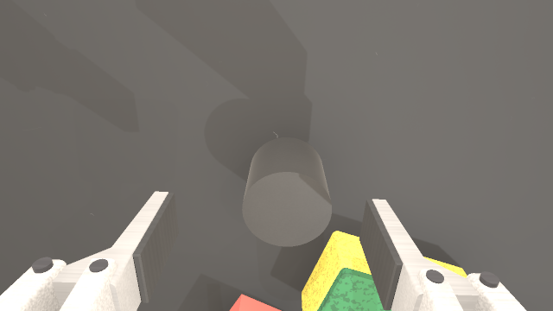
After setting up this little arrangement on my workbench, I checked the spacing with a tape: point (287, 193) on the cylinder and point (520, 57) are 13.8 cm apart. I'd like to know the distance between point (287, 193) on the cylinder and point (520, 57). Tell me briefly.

13.8 cm

